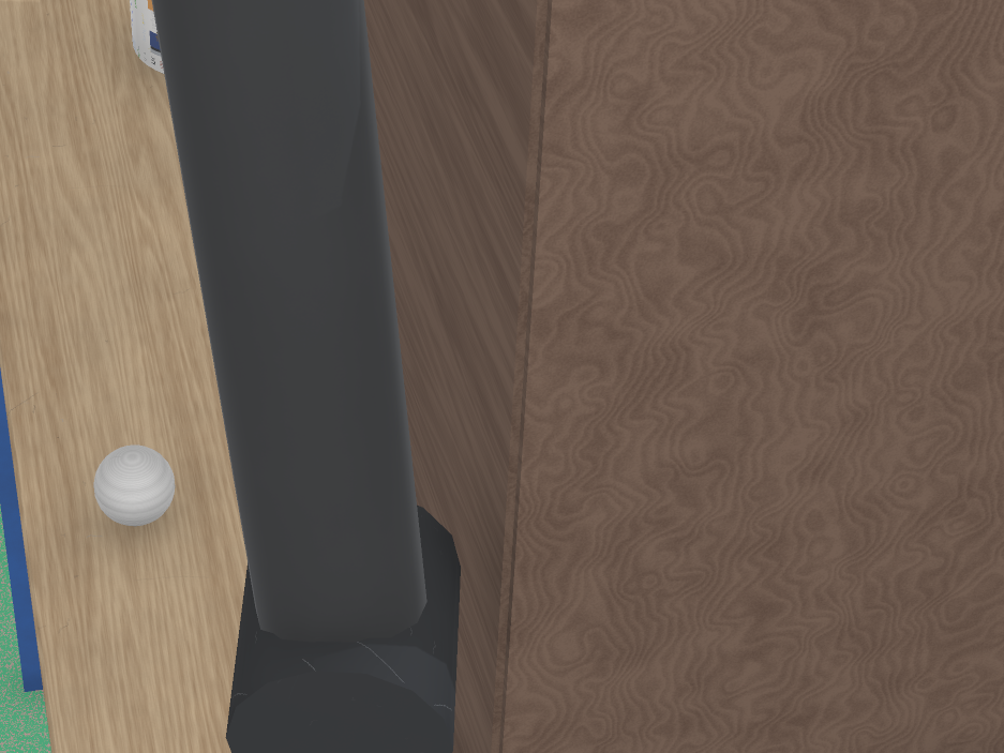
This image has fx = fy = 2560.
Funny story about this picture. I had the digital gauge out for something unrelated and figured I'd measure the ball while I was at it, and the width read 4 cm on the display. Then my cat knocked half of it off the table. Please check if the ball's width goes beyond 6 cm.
Nope
